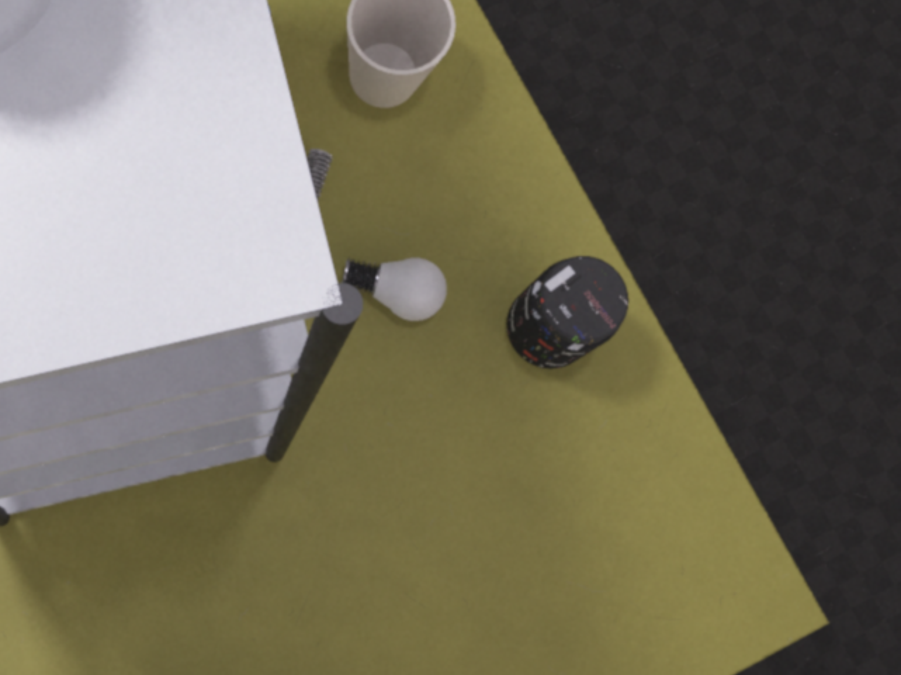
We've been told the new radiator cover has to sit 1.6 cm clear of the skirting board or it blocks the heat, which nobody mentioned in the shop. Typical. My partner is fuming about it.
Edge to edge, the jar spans 6 cm.
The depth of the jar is 101 cm.
